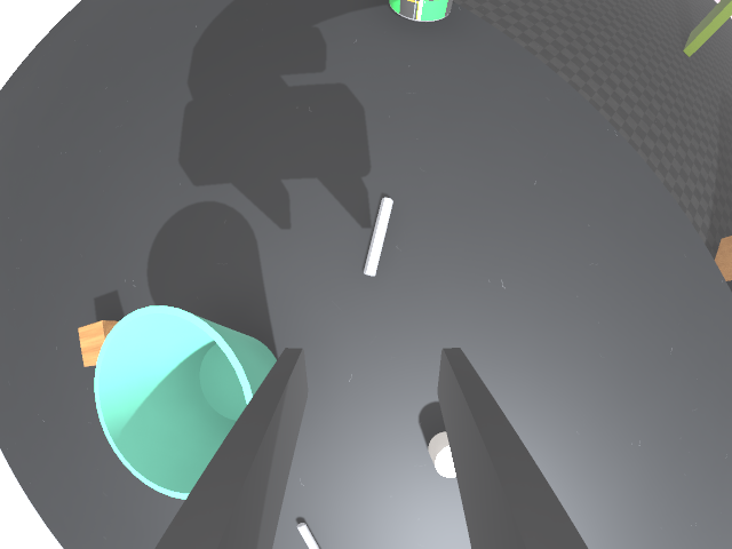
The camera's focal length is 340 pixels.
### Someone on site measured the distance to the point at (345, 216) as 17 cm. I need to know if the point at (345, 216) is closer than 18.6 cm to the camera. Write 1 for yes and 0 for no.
1

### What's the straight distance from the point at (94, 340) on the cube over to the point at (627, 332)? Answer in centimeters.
~29.9 cm.

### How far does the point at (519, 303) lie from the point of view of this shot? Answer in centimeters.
~16.2 cm.

